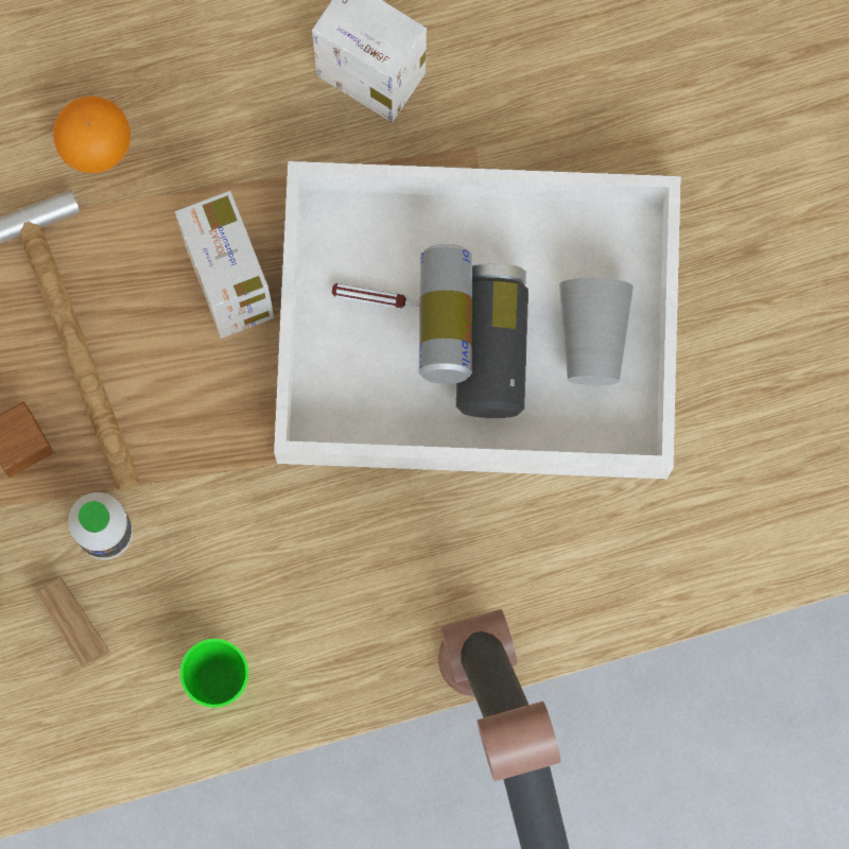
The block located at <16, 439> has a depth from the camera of 3.08 meters.
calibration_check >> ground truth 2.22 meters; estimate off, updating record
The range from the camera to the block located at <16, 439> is 2.22 meters.
